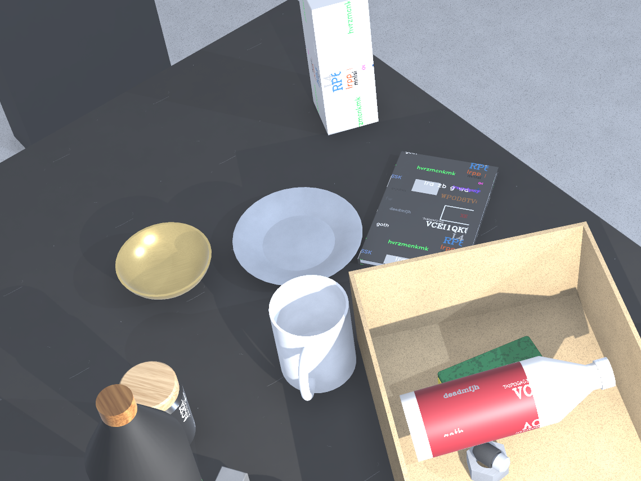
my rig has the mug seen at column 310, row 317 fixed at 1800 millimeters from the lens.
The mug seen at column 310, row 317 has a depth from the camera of 1800 millimeters.
